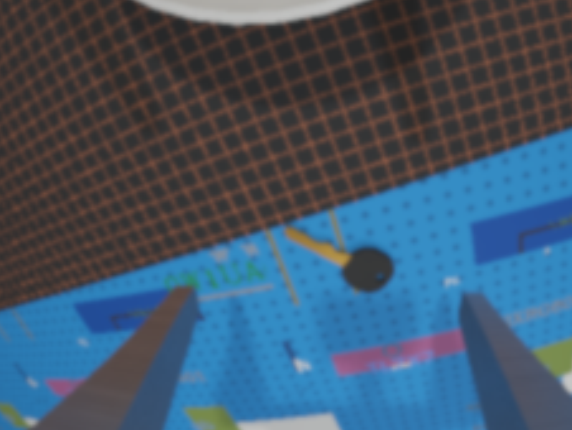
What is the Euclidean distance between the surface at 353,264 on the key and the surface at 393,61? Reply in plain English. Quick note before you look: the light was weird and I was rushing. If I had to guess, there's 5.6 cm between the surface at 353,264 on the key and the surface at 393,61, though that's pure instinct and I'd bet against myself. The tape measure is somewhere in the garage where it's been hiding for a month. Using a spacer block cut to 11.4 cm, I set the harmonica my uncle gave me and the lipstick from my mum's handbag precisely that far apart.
~8.7 cm
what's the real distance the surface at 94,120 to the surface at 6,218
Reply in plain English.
About 8.9 cm apart.
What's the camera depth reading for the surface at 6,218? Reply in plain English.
Close to 20.6 cm.
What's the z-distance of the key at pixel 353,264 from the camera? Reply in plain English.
The camera is 18.8 cm from the key at pixel 353,264.
